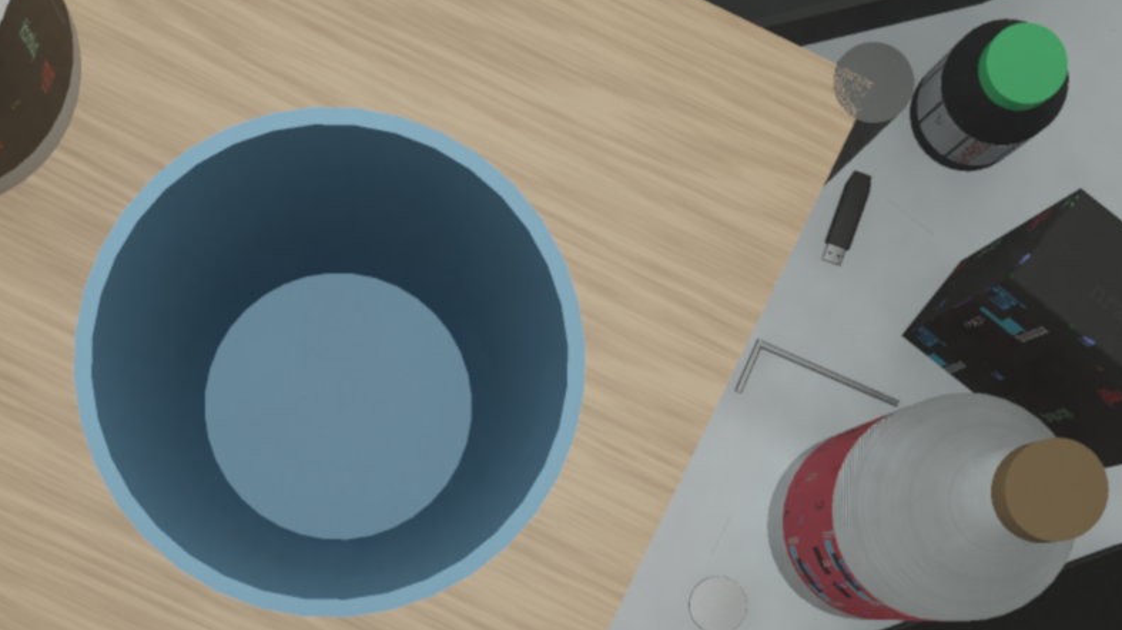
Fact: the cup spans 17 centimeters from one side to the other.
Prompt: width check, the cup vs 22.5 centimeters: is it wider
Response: No.

